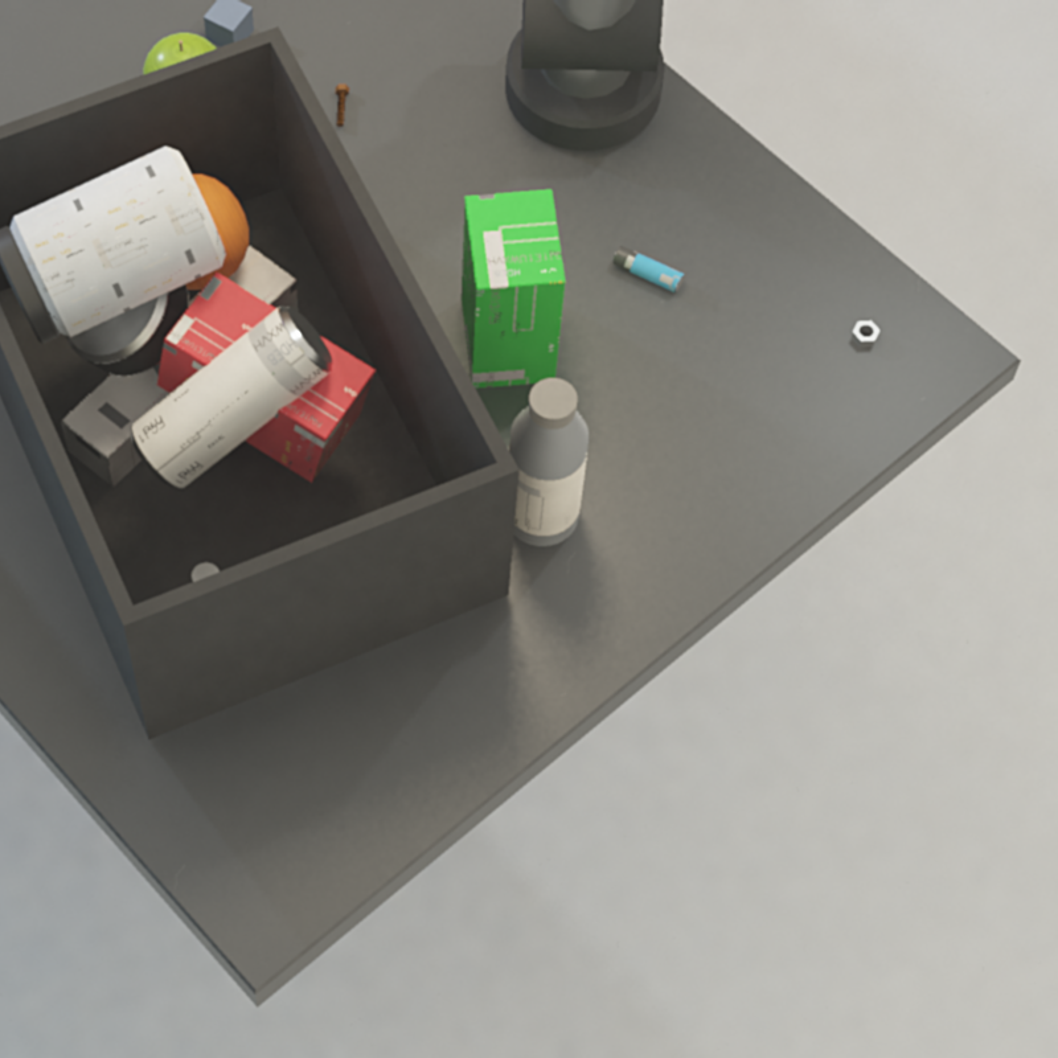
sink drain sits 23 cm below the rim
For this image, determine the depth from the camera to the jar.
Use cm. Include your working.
Actual span ≈ 13.2 cm
Opposite edges: (14, 289), (202, 202)
Span in pixels = √((202 − 14)² + (289 − 202)²) = 207 px
Focal length ≈ 2500 px
Distance from the camera = focal length × actual span / span in pixels = 2500 × 13.2 / 207 = 159.4 cm
